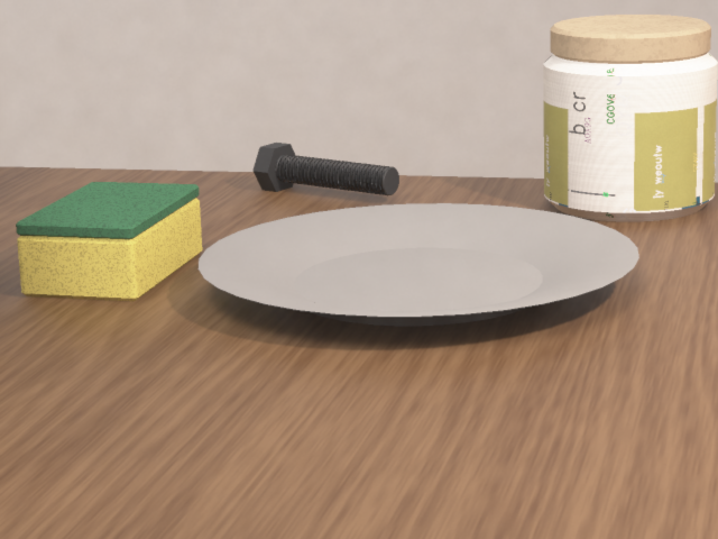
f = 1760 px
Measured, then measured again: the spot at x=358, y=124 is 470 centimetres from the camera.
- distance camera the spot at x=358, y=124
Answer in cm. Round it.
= 470
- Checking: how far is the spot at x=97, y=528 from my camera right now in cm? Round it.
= 72
